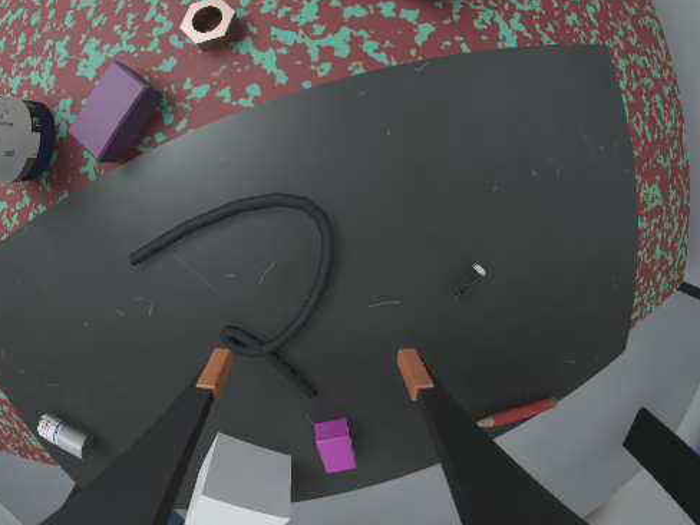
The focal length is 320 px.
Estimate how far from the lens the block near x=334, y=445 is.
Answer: 184mm
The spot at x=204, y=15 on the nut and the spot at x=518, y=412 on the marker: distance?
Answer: 352mm
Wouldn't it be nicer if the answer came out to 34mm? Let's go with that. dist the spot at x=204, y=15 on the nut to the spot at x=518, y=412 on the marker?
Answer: 352mm
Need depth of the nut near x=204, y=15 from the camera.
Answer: 115mm
